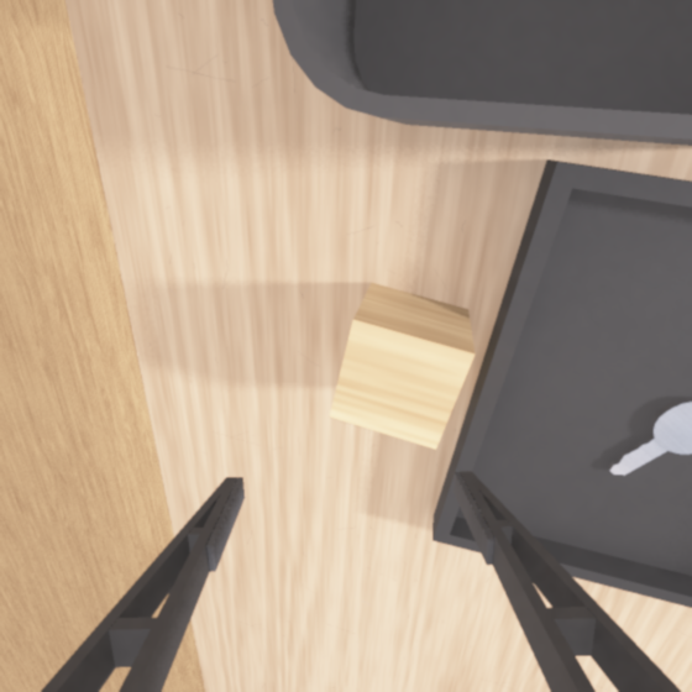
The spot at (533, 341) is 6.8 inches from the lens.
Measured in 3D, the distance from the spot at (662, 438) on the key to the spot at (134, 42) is 10 inches.
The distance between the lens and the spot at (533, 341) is 6.8 inches.
